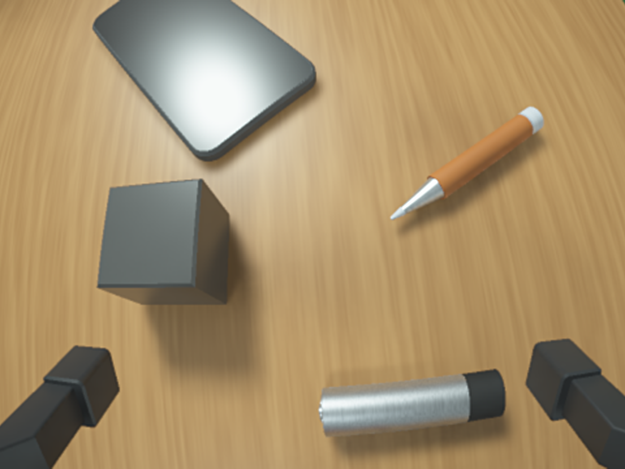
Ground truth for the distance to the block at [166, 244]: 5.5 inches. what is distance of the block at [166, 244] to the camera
5.5 inches.

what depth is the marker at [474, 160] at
6.6 inches.

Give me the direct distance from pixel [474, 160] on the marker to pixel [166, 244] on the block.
4.9 inches.

